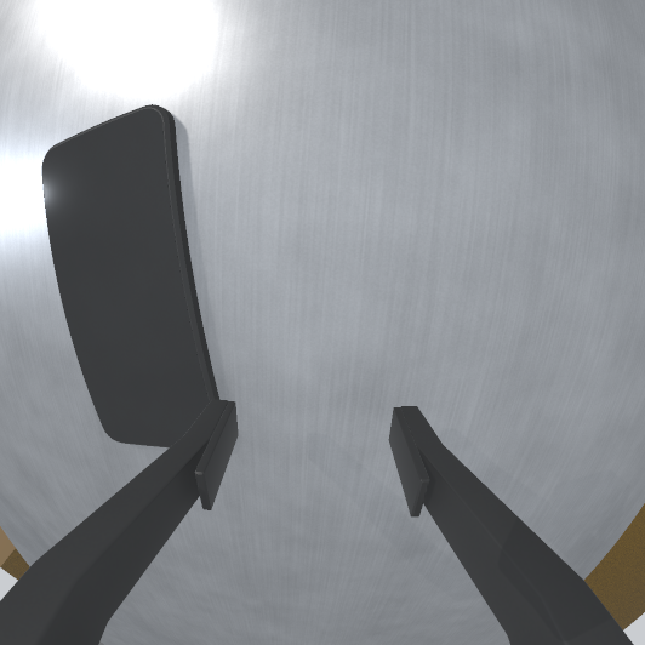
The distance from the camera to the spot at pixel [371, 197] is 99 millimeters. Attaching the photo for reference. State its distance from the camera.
99 millimeters

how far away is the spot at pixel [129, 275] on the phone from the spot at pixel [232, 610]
242 millimeters

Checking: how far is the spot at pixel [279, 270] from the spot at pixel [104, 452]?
131 millimeters

